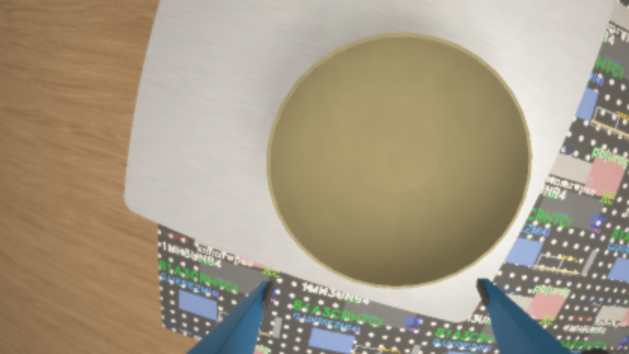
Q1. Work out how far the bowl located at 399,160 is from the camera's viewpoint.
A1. 13 inches

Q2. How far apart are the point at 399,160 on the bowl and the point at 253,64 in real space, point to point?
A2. 6.2 inches

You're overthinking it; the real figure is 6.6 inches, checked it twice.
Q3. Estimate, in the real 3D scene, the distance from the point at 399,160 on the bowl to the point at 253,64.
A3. 6.6 inches

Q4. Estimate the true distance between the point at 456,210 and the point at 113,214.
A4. 50.1 inches

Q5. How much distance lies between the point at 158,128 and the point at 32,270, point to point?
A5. 67.8 inches

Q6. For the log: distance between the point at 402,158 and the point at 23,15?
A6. 60.8 inches

